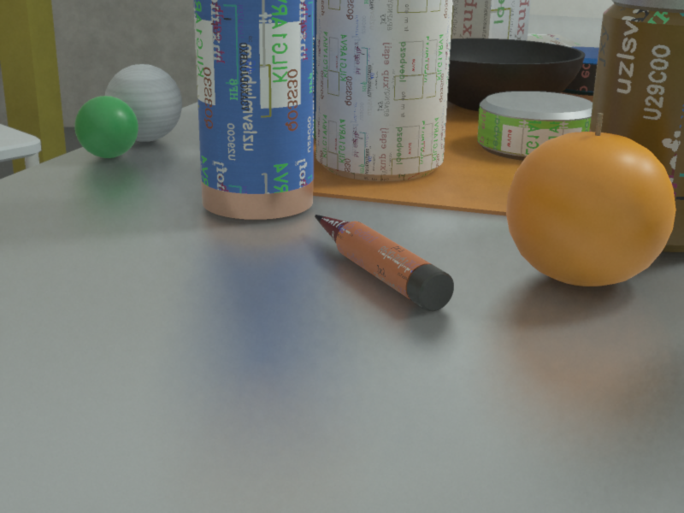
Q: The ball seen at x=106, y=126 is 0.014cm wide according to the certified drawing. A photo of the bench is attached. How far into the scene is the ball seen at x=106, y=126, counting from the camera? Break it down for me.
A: 0.014cm can't be right, so I'll go by the picture.
Actual size: about 4.2 cm
Edge pixels: (78, 112), (134, 141)
Size in pixels = sqrt((134 - 78)^2 + (141 - 112)^2) = 63 px
Focal length: about 910 px
Depth = focal length * actual size / size in pixels = 910 * 4.2 / 63 = 60.7 cm
